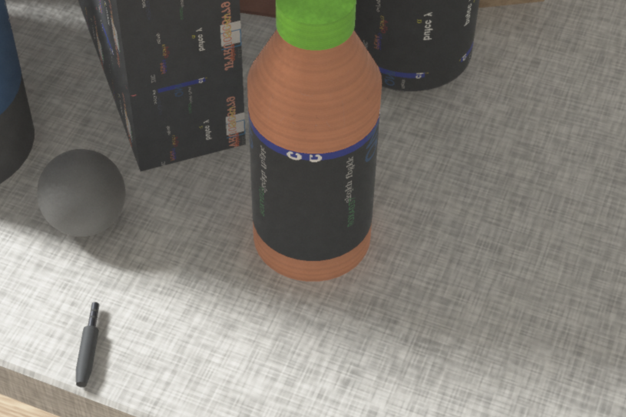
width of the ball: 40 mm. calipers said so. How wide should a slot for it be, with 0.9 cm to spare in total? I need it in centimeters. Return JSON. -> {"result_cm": 4.9}
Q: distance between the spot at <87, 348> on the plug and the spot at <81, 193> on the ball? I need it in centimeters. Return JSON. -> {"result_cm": 7}
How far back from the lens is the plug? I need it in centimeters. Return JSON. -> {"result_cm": 54.3}
